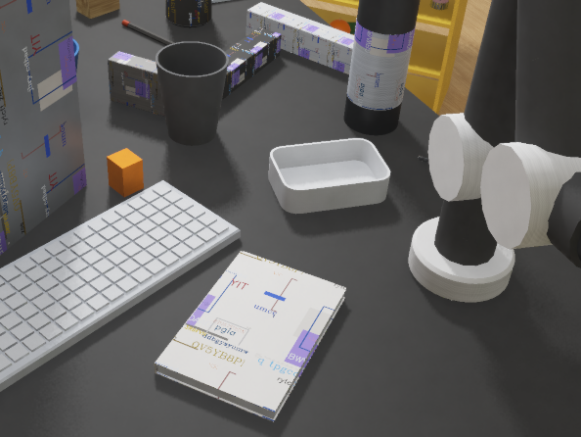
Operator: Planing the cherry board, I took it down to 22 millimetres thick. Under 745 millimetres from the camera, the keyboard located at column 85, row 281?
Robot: nope
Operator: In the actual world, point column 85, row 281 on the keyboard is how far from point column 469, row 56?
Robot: about 2365 millimetres
